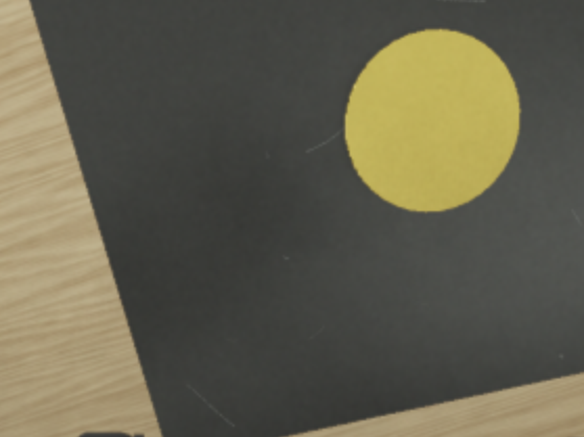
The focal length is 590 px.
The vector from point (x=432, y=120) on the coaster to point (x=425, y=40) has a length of 4.3 centimeters.
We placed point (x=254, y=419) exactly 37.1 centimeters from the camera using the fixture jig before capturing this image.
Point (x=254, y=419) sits 37.1 centimeters from the camera.
